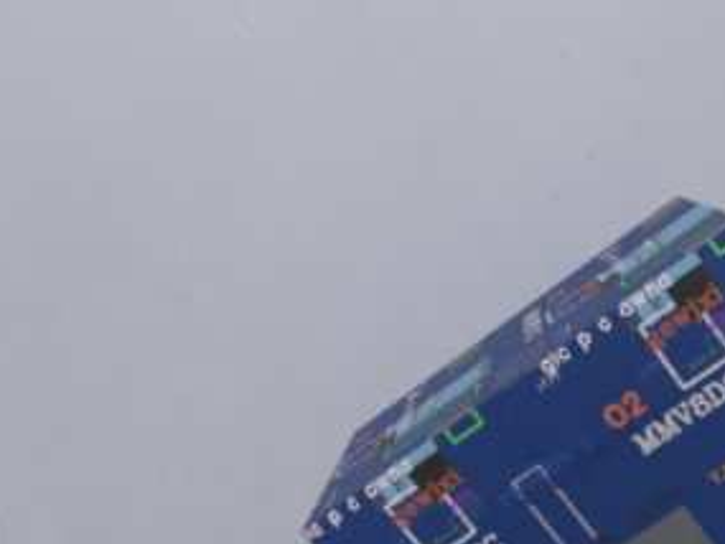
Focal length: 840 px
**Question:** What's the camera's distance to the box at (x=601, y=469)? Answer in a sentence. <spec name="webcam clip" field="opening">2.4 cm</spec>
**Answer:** The distance from the camera to the box at (x=601, y=469) is 20 cm.

